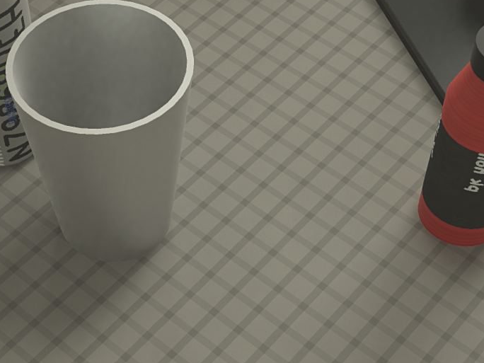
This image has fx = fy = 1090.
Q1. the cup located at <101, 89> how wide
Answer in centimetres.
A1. approx. 8 cm

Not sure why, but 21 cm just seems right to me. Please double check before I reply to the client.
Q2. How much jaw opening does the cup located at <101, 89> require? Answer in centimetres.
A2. approx. 8 cm

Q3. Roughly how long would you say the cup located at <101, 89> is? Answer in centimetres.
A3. approx. 13 cm

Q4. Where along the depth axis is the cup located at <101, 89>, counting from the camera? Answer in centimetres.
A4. approx. 54 cm

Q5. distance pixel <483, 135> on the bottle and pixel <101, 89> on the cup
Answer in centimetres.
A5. approx. 18 cm

